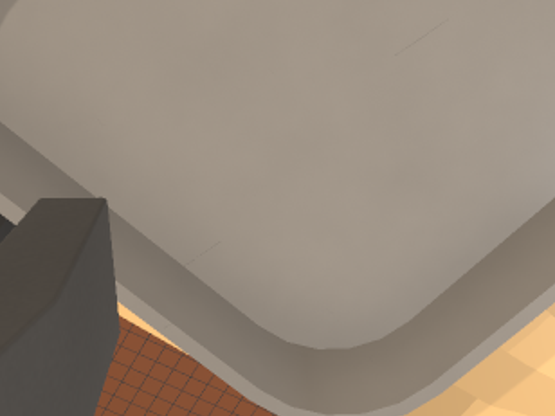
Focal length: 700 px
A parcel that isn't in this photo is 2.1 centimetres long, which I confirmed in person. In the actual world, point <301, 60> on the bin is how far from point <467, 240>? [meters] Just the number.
0.122
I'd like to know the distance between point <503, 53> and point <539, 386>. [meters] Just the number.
0.188
